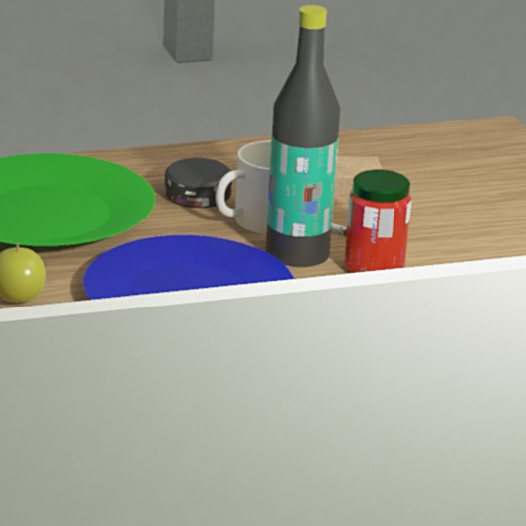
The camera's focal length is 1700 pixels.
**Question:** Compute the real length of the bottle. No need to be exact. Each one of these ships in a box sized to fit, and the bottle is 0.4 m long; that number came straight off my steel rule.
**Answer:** 0.4 m

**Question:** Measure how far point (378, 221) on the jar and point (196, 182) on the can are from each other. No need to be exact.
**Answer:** 0.4 m

